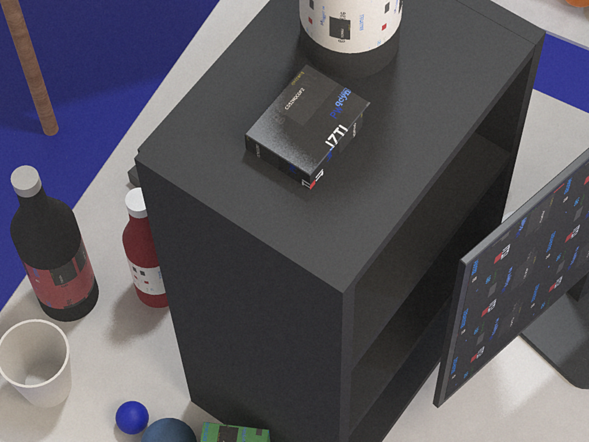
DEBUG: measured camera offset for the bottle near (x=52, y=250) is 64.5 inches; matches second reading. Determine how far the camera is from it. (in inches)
64.5 inches
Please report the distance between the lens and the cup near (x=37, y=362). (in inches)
approx. 69.6 inches
